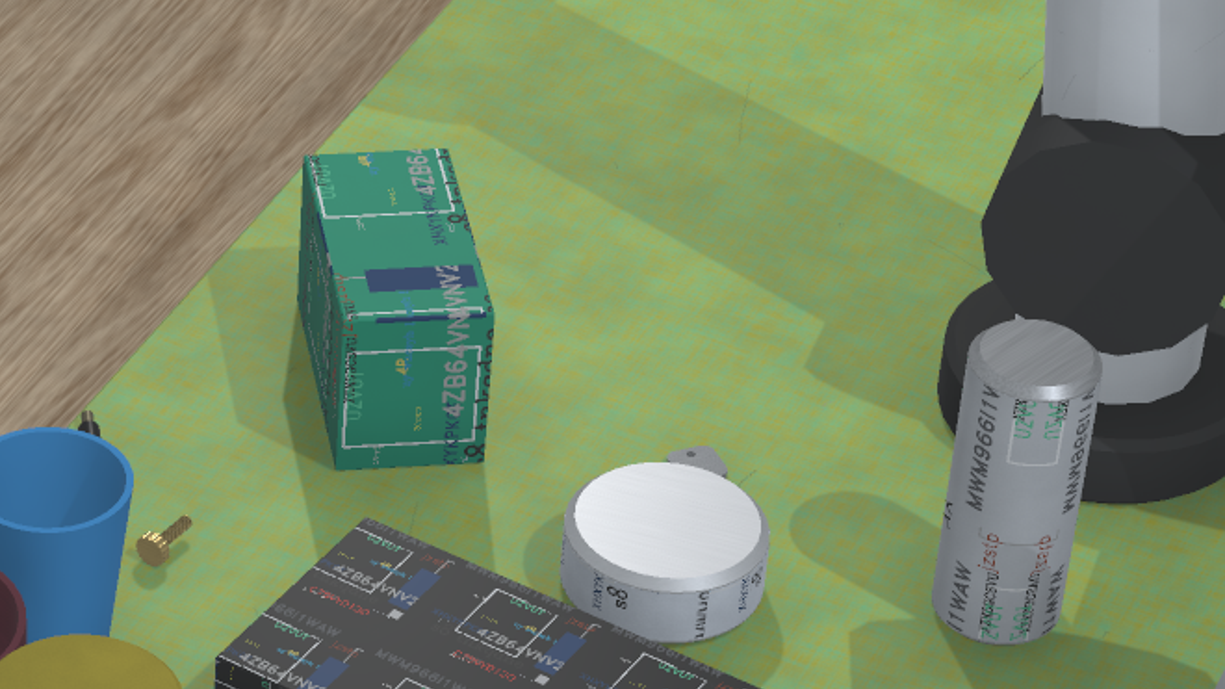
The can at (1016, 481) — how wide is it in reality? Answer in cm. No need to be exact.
It's about 5 cm across.
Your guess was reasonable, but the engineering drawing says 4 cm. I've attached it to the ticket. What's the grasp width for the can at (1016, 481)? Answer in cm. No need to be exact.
4 cm
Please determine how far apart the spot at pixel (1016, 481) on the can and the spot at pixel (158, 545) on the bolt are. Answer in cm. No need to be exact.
Straight line: 27 cm.
